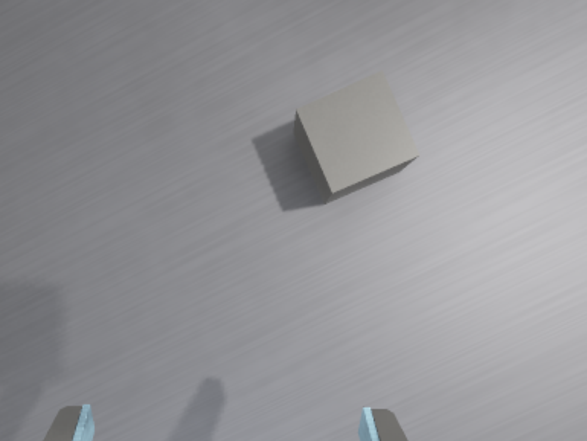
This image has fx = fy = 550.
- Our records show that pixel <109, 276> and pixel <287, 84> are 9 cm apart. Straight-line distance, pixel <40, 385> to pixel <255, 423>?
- 7.7 cm
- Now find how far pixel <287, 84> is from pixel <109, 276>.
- 9 cm, as you mentioned.
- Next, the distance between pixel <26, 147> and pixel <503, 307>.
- I get 17.2 cm.
